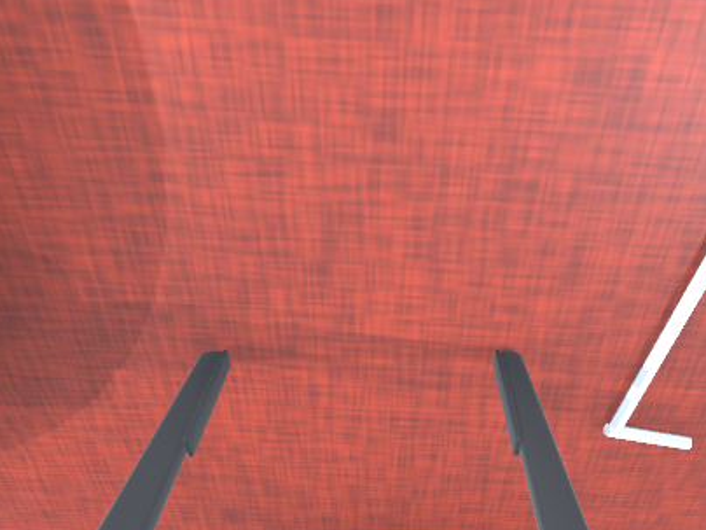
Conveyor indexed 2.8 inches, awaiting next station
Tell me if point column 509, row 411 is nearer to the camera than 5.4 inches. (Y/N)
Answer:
Y
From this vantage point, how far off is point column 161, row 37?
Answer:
~4.2 inches
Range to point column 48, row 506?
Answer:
~7.1 inches
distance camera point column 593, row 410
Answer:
~5.5 inches
